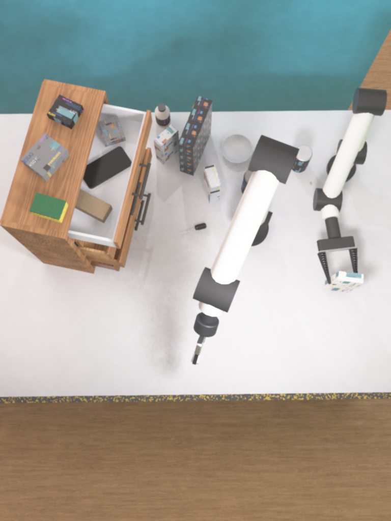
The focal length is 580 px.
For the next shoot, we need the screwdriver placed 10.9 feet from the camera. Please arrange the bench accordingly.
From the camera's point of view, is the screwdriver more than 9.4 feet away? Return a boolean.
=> false
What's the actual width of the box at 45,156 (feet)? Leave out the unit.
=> 0.4
